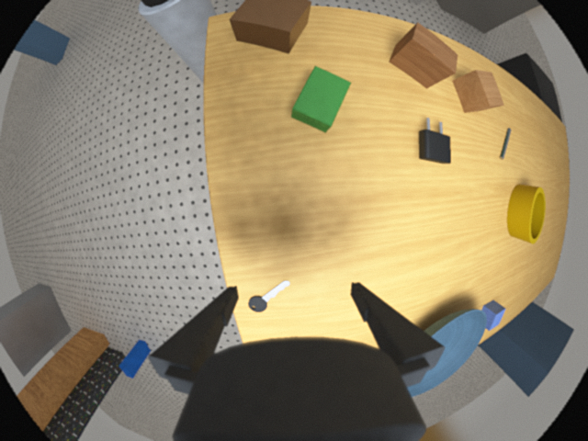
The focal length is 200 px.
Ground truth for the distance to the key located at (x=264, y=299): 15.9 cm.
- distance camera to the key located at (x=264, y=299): 15.9 cm
